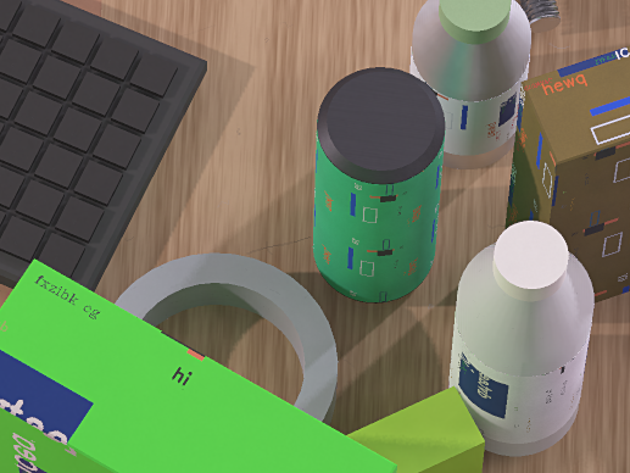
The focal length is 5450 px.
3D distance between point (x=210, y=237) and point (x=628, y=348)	0.19m
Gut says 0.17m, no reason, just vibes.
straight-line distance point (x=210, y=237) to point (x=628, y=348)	0.19m
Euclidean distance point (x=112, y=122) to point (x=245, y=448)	0.3m
